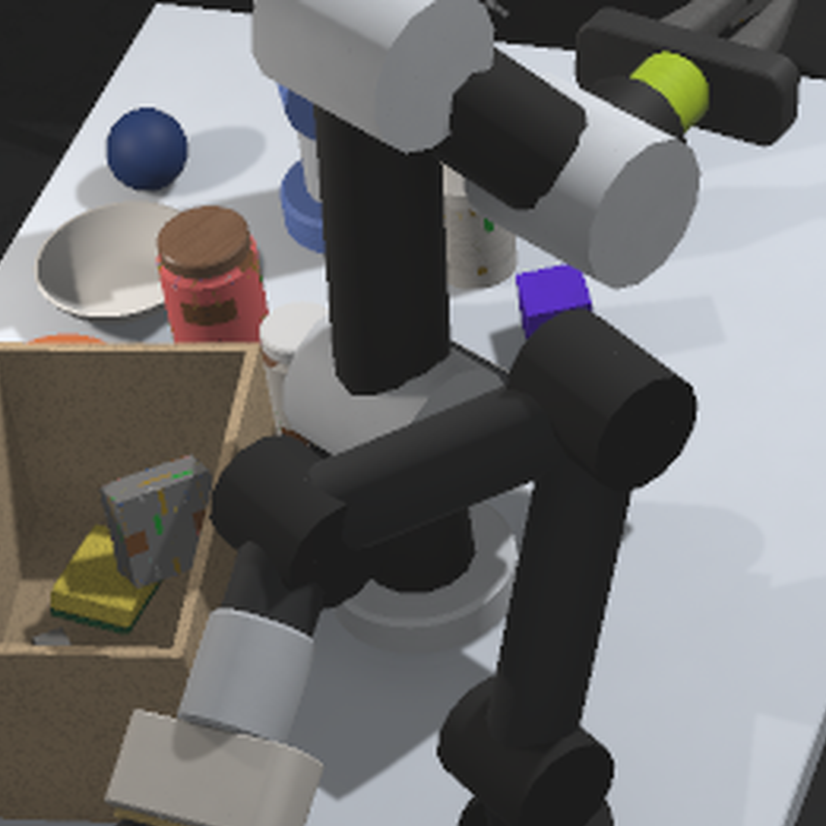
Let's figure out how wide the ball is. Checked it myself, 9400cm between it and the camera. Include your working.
9400cm can't be right, so I'll go by the picture.
Depth ≈ 298.2 cm
Edges: (118, 121), (176, 180)
Span in the image = √((176 - 118)² + (180 - 121)²) = 83 px
Focal length ≈ 3740 px
Real span = depth · span in the image / focal length = 298.2 · 83 / 3740 = 6.6 cm
